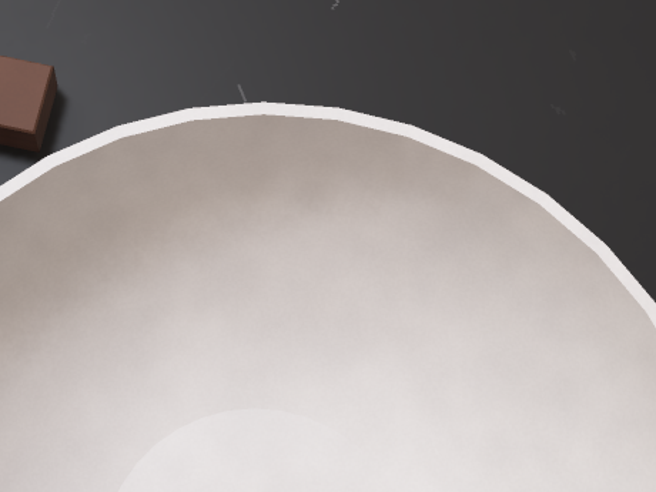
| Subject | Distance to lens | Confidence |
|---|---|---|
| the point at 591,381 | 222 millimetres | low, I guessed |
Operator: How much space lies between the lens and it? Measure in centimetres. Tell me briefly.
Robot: Looks like 30.1 centimeters.
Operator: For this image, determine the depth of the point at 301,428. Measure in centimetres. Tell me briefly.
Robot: Approximately 32.5 centimeters.
